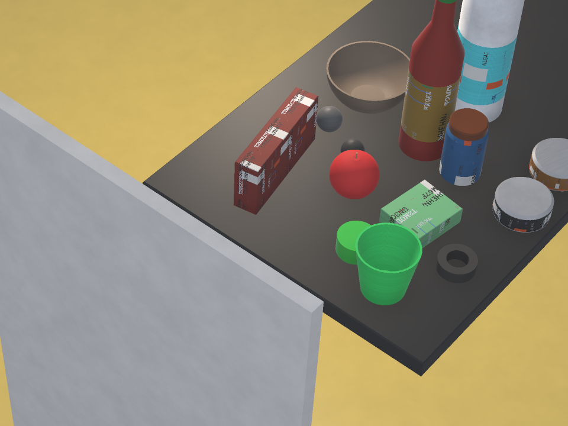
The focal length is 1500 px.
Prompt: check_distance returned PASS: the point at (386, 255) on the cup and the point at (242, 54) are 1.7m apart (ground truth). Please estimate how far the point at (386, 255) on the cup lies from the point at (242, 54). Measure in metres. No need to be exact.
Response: 1.7

